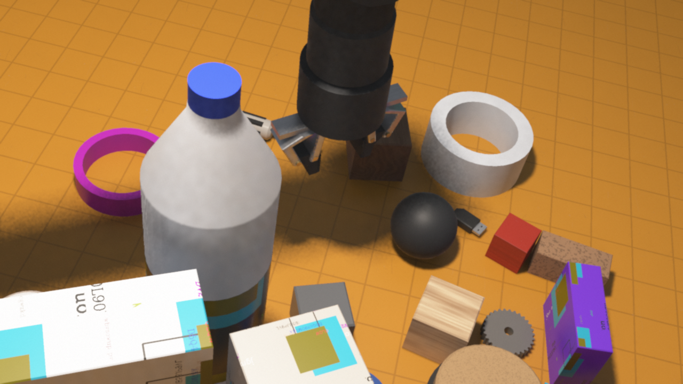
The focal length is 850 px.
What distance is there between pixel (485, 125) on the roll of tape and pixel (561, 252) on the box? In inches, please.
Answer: 7.2
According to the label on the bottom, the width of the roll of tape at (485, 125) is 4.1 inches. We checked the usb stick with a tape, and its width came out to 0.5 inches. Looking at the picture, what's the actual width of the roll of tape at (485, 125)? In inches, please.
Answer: 4.1
